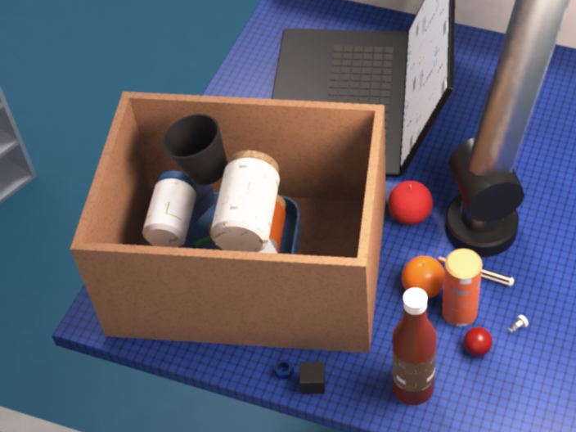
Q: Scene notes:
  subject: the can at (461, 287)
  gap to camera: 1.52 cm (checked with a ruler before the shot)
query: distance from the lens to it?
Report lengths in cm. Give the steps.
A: 1.52 cm can't be right, so I'll go by the picture.
Actual size ~ 5.1 cm
Opposite edges: (443, 286), (478, 288)
Size in pixels = sqrt((478 - 443)**2 + (288 - 286)**2) = 35 px
Focal length ~ 1050 px
Distance from the camera = focal length * actual size / size in pixels = 1050 * 5.1 / 35 = 153.0 cm
